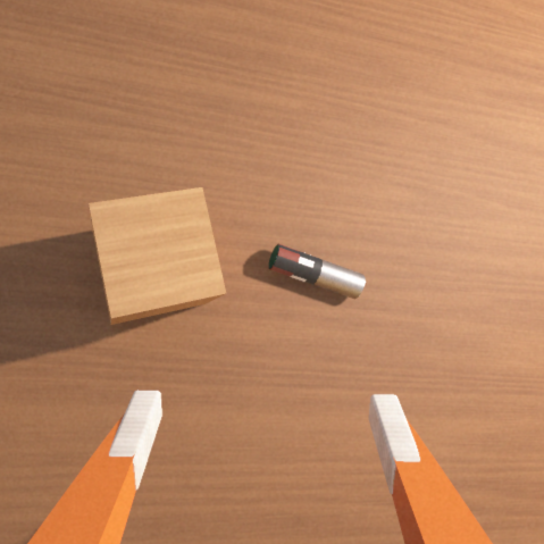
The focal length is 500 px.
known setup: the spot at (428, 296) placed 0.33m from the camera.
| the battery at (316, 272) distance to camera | 0.29m. |
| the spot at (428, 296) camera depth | 0.33m. |
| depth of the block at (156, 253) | 0.23m. |
